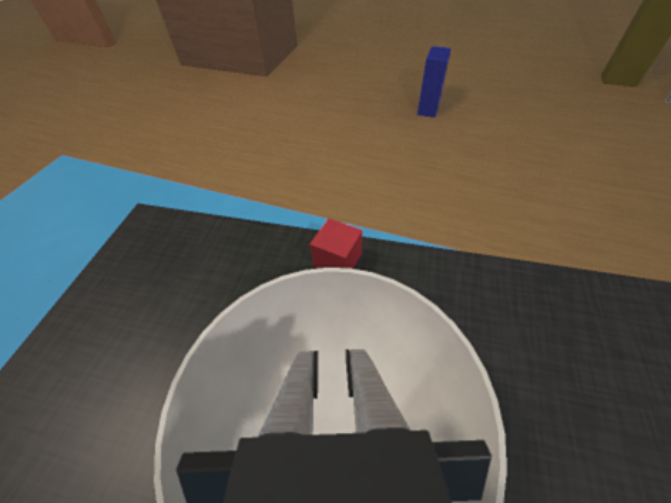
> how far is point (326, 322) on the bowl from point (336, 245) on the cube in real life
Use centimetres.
7 cm
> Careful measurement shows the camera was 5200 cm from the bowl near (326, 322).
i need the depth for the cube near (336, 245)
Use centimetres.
29.6 cm
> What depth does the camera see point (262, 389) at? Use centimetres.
24.6 cm
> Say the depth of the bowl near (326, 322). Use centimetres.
I think there's been a mix-up: it looks like 26 cm, not 5200 cm.
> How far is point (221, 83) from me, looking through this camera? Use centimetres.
206 cm
